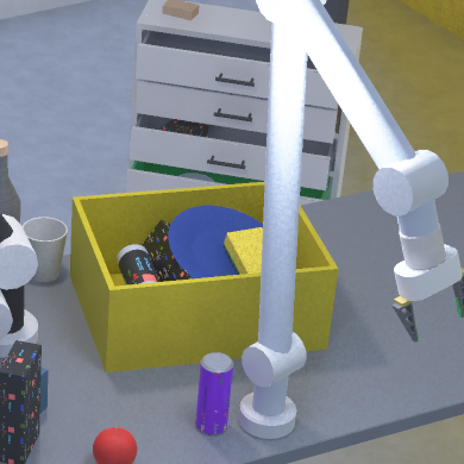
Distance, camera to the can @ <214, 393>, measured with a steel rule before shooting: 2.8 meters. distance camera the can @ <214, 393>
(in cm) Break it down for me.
Distance ≈ 280.0 cm (from the question)
There's nothing to calculate: the depth is 280.0 cm.
